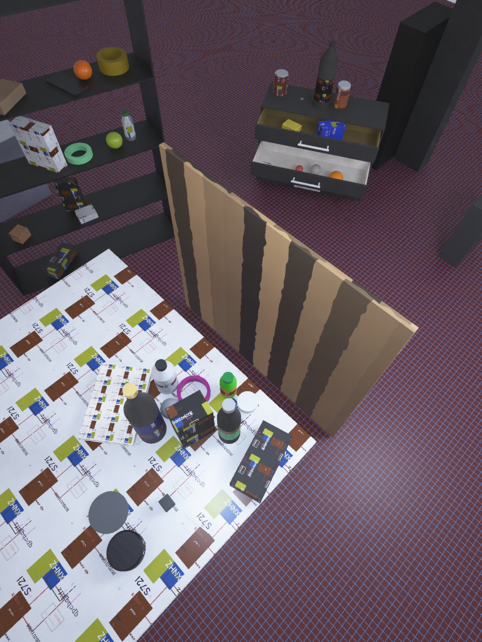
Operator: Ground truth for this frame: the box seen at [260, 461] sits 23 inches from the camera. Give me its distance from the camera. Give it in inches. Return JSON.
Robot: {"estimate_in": 23}
